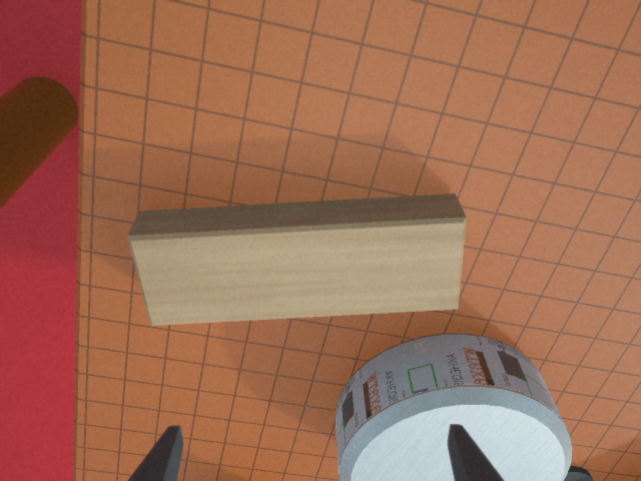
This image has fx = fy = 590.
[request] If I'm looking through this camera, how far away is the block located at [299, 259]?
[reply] roughly 0.183 meters
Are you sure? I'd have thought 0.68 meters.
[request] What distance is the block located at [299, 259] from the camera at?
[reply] roughly 0.183 meters
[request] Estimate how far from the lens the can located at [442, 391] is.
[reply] roughly 0.196 meters
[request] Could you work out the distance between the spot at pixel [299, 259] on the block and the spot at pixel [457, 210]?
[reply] roughly 0.05 meters
